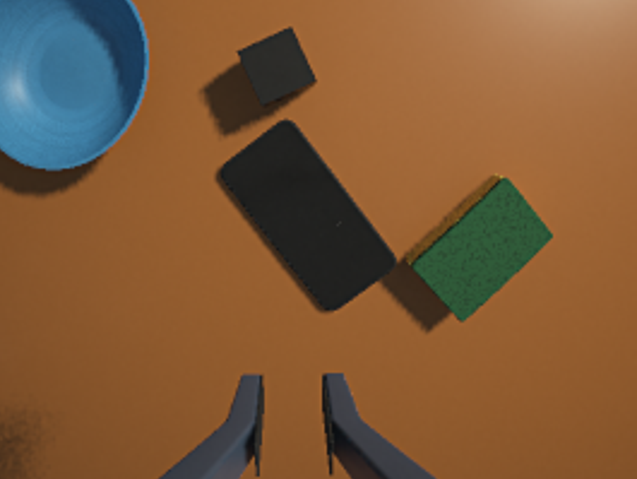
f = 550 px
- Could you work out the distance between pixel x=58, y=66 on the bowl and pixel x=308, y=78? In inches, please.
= 8.5
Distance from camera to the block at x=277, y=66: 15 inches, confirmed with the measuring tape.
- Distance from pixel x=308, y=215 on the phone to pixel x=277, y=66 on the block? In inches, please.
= 4.9
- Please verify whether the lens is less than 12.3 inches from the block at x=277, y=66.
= No.
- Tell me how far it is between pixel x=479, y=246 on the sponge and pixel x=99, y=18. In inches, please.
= 14.3
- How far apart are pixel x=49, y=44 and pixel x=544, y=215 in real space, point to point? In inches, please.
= 18
